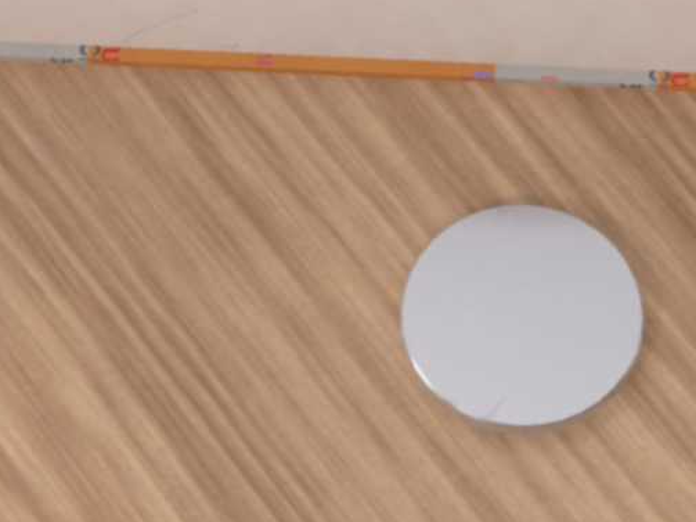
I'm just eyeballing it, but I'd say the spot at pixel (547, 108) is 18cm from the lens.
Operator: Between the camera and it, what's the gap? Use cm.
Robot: 35.9cm
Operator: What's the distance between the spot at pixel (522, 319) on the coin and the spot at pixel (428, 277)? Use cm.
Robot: 0.9cm
